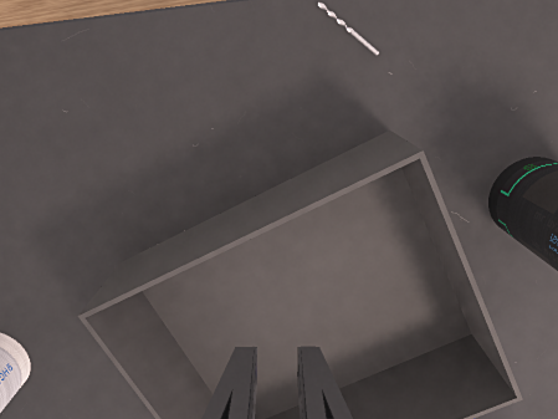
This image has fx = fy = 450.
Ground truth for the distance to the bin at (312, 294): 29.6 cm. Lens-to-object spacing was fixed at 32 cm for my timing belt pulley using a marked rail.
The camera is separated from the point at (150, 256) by 26.7 cm.
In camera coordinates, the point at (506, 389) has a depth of 25.4 cm.
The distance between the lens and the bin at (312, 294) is 29.6 cm.
